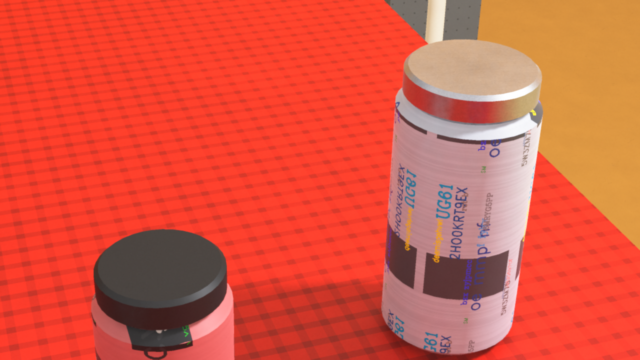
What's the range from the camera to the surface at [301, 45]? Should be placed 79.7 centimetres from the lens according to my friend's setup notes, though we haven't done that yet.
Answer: The surface at [301, 45] sits 89 centimetres from the camera.
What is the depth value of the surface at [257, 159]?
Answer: The surface at [257, 159] sits 73.4 centimetres from the camera.
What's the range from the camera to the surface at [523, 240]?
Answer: The distance from the camera to the surface at [523, 240] is 55 centimetres.
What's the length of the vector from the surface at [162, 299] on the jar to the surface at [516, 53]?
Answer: From the surface at [162, 299] on the jar to the surface at [516, 53] it is 20.8 centimetres.
